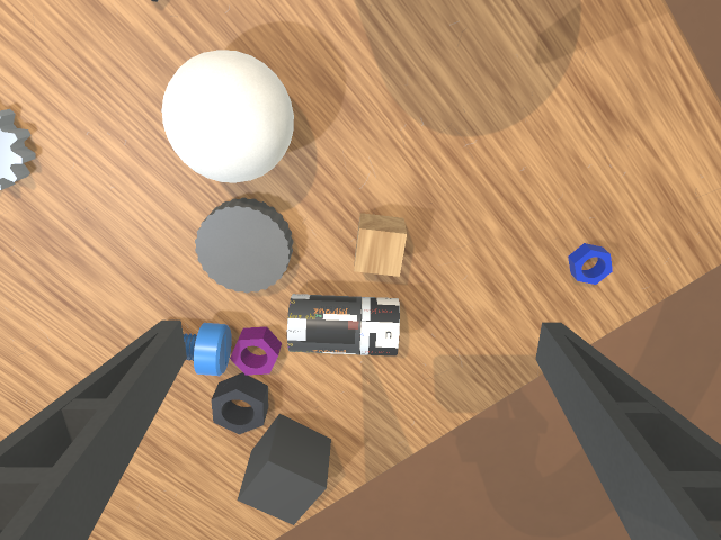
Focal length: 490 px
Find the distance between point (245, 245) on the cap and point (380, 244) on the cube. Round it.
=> 0.07 meters
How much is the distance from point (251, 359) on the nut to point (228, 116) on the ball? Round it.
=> 0.16 meters
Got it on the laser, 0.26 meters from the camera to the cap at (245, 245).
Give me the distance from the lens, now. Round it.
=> 0.26 meters
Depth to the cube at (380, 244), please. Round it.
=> 0.25 meters
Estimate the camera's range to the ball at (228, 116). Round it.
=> 0.19 meters
